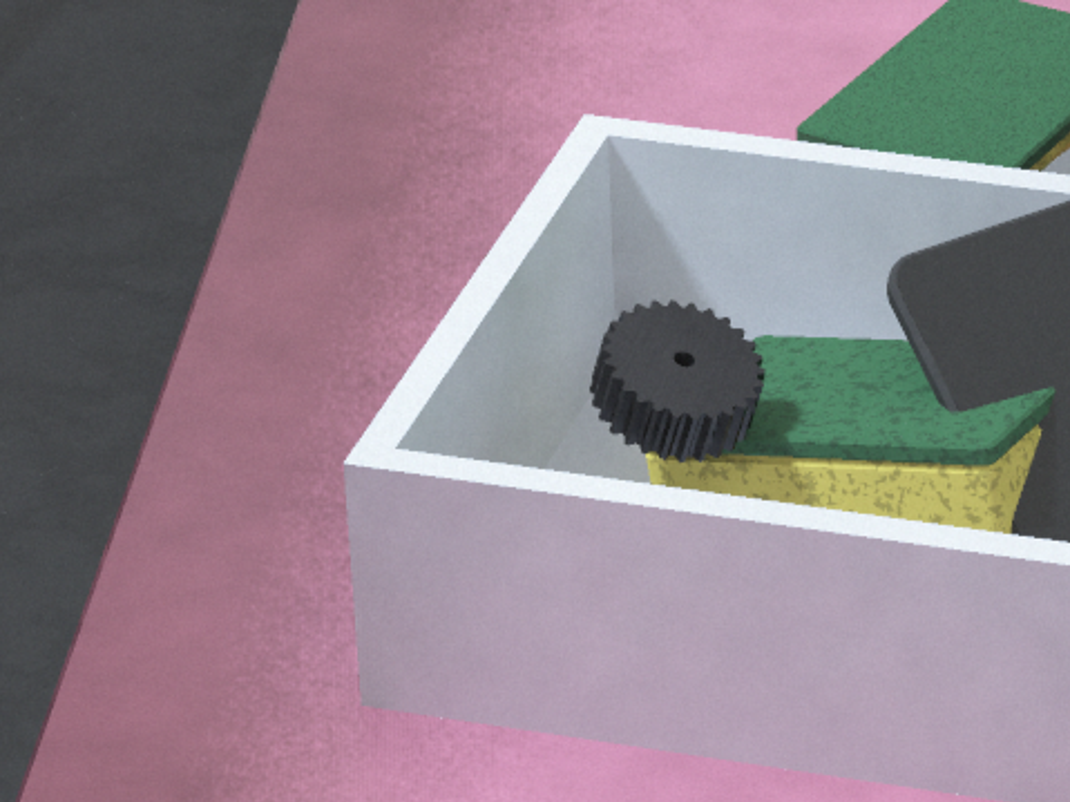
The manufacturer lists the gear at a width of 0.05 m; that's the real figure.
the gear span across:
0.05 m.
